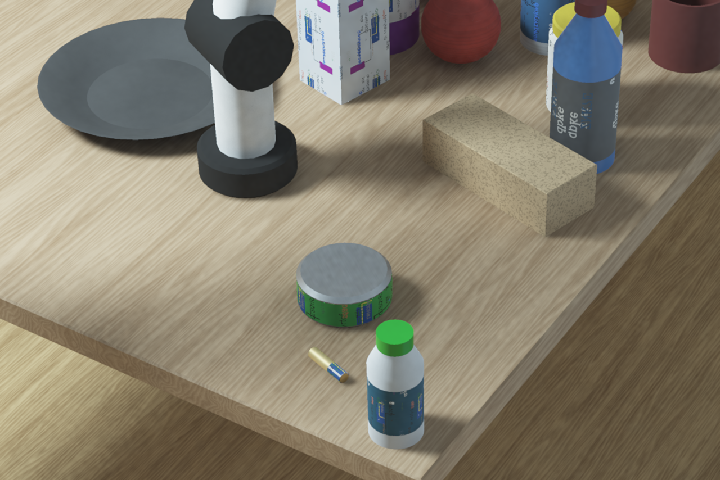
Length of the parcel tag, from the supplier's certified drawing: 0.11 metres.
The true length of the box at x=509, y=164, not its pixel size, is 0.18 metres.
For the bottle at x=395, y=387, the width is 0.05 metres.
